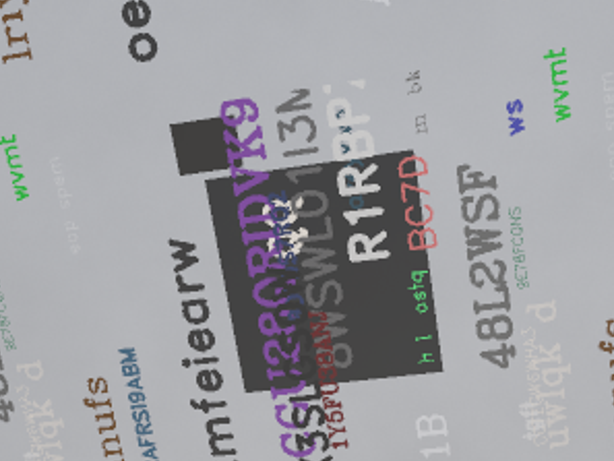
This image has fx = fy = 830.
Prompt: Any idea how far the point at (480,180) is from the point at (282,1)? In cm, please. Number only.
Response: 7.3

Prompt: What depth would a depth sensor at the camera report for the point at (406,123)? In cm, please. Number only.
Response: 23.1

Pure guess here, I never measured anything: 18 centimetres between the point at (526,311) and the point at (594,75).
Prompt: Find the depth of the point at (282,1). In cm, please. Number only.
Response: 23

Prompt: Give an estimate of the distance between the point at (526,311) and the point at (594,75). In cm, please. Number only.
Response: 6.8

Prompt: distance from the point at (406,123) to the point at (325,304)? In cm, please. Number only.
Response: 5.8

